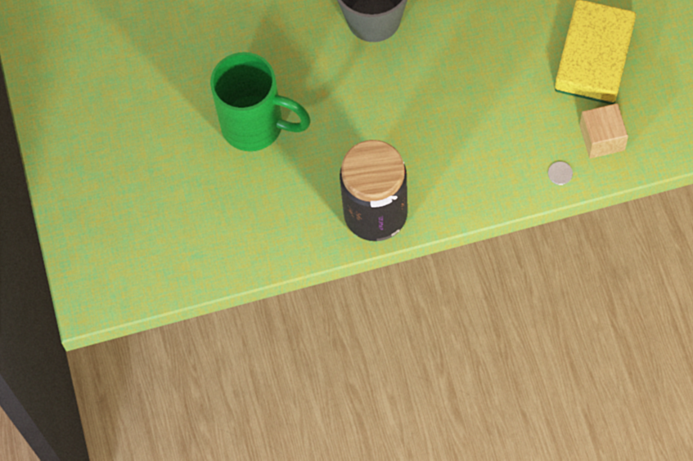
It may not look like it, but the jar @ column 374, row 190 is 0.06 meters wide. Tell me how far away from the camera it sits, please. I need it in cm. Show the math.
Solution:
Real span ~ 6.0 cm (given)
Edges: (341, 190), (407, 190)
Apparent span = 407 - 341 = 66 px
Focal length ~ 1890 px
Depth = focal length * real span / apparent span = 1890 * 6.0 / 66 = 171.8 cm
